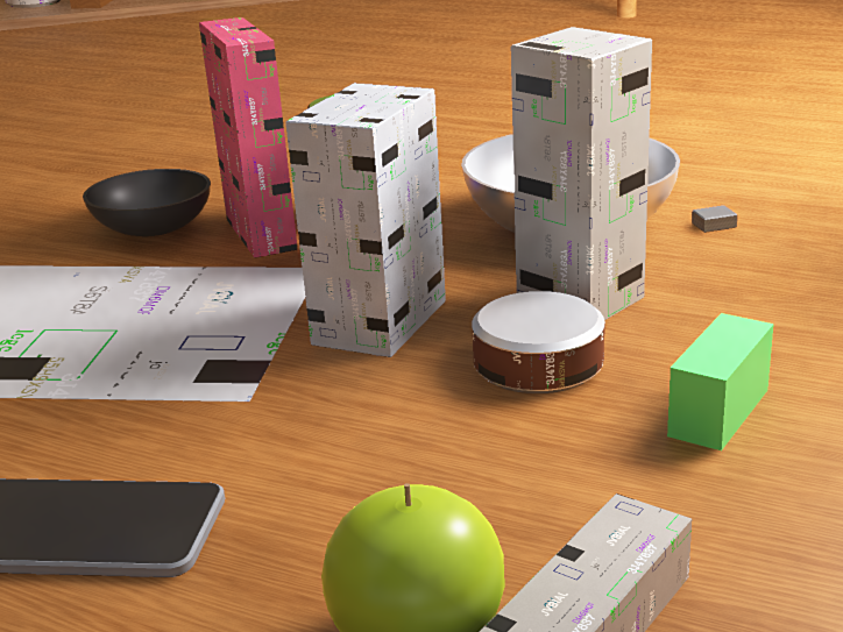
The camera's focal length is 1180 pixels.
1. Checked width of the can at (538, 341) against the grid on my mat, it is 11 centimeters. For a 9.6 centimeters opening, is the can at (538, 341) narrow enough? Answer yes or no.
no
